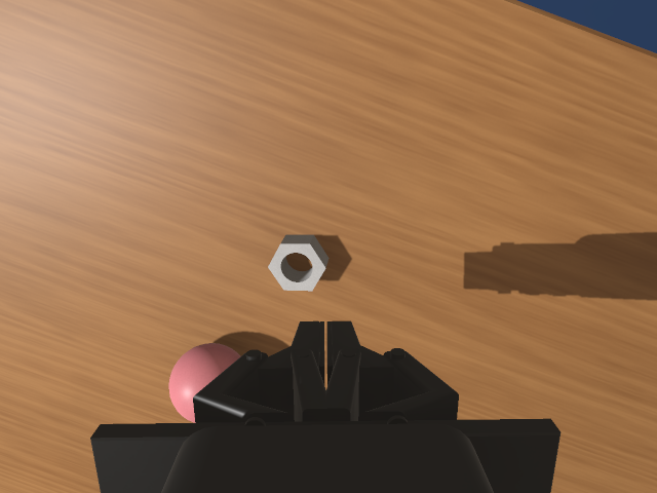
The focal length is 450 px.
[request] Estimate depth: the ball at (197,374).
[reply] ~232 mm
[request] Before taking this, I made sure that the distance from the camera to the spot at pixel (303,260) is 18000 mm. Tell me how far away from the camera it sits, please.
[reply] 18000 mm can't be right. It looks like about 242 mm.
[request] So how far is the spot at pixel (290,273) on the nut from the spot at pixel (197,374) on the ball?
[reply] ~69 mm
